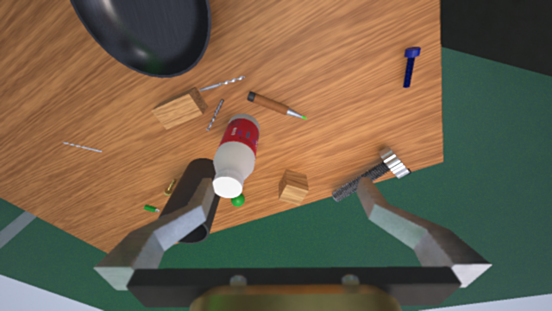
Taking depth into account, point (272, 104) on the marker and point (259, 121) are 4 centimetres apart.
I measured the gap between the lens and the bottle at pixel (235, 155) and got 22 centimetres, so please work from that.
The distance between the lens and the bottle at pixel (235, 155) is 22 centimetres.
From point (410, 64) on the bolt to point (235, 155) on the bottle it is 23 centimetres.
